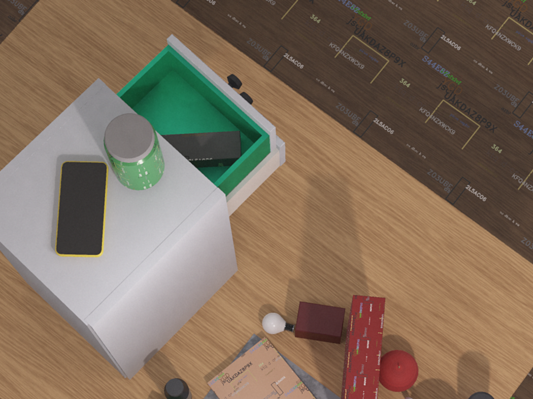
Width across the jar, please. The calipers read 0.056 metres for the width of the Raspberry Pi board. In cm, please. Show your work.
Distance from the camera ≈ 204.6 cm
Endpoints: (109, 161), (158, 142)
Apparent size = √((158 − 109)² + (161 − 142)²) = 53 px
Focal length ≈ 1430 px
Physical size = distance from the camera × apparent size / focal length = 204.6 × 53 / 1430 = 7.6 cm
